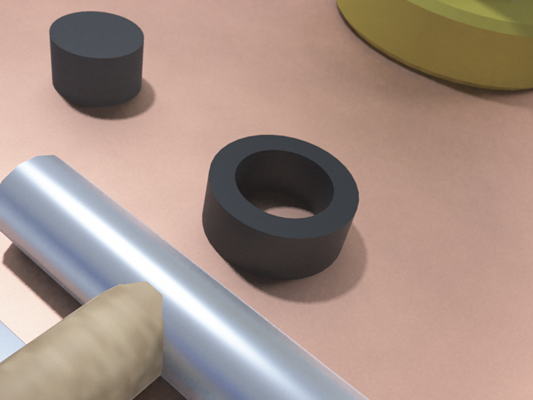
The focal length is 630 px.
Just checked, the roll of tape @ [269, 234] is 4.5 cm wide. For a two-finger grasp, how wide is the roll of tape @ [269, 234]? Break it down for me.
Physical size = 4.5 cm (your figure)
Answer: 4.5 cm
